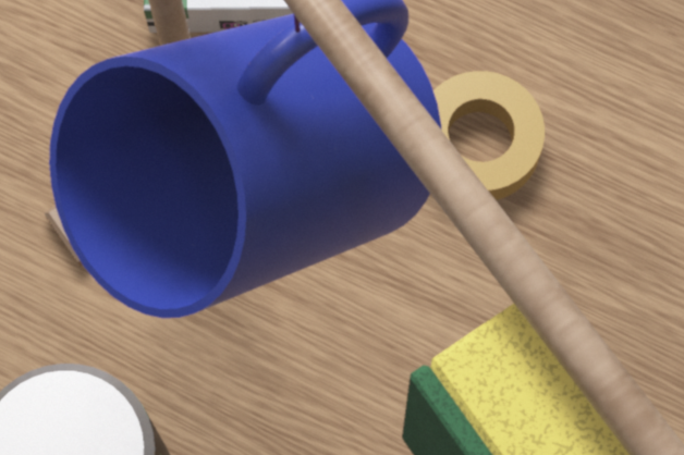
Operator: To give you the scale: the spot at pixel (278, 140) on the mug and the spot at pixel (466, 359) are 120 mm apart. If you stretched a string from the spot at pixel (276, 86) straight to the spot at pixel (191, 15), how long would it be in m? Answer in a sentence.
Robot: Taking depth into account, the spot at pixel (276, 86) and the spot at pixel (191, 15) are 0.376 metres apart.
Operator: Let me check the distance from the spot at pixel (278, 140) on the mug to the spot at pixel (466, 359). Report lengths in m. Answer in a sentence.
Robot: A string stretched from the spot at pixel (278, 140) on the mug to the spot at pixel (466, 359) would measure 0.12 metres.
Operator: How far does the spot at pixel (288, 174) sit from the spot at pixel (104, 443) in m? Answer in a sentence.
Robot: The 3D distance between the spot at pixel (104, 443) and the spot at pixel (288, 174) comes to 0.255 metres.
